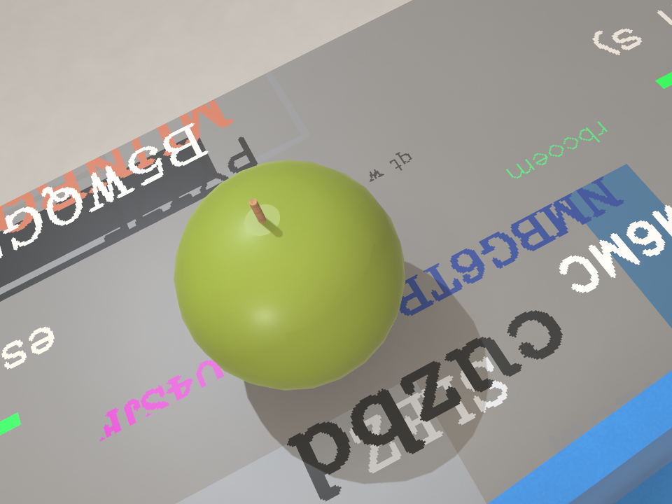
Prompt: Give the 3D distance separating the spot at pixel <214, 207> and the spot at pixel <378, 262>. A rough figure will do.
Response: 0.06 m

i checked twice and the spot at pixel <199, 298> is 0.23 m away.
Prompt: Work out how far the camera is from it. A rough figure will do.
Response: 0.23 m

